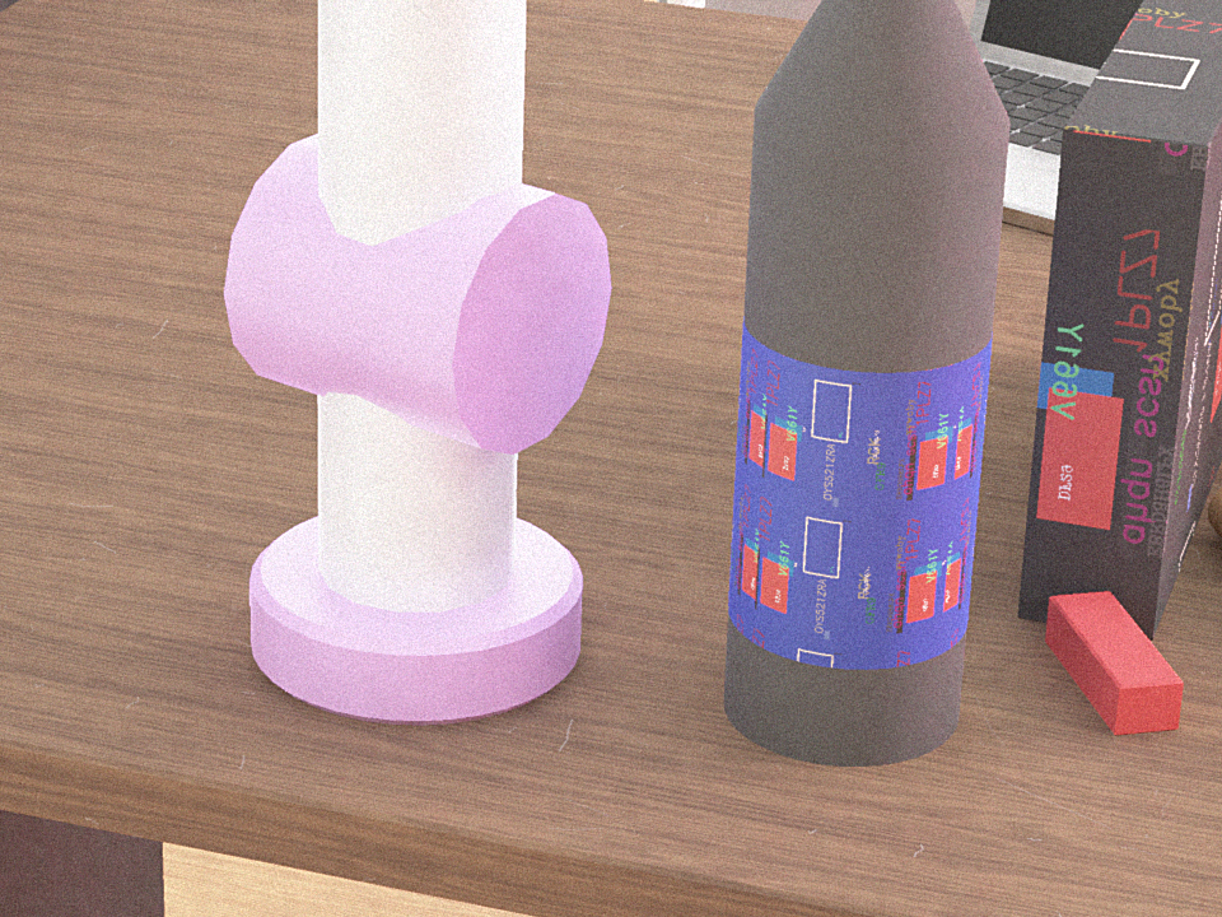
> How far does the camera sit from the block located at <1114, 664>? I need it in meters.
roughly 1.26 m
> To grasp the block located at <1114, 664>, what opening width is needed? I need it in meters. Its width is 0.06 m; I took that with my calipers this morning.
0.06 m
